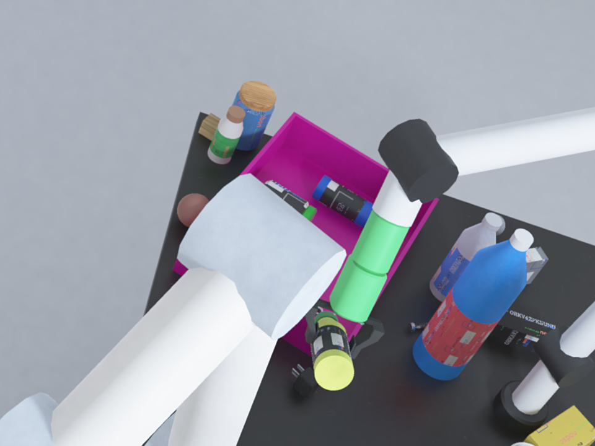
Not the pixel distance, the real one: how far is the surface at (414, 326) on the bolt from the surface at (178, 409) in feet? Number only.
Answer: 2.4
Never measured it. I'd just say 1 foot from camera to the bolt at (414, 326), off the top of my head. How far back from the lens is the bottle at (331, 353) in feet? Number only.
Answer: 4.4
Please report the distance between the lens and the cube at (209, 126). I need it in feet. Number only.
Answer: 6.9
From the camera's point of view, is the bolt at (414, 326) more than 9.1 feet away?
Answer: no
